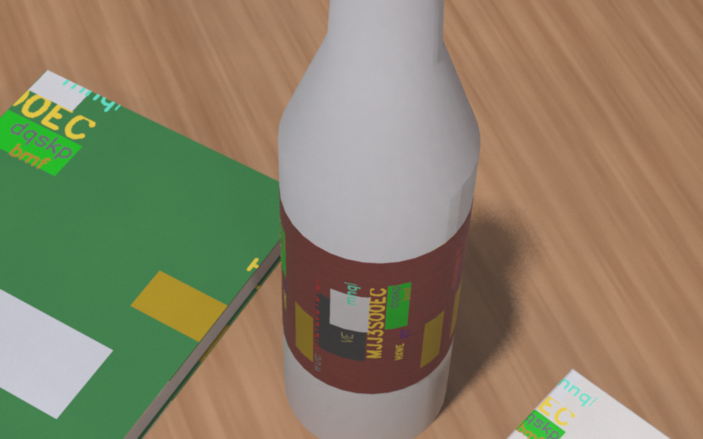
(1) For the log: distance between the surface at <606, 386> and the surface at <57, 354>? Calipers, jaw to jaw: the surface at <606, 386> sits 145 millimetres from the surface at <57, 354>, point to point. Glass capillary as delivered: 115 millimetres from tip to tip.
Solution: 145 millimetres
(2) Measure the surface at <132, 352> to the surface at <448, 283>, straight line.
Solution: 96 millimetres
